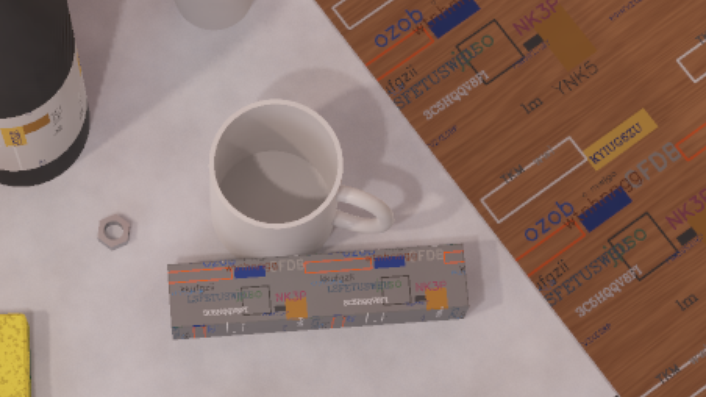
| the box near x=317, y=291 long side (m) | 0.18 |
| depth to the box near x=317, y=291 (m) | 1.51 |
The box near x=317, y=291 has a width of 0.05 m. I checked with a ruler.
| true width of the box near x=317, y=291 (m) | 0.05 |
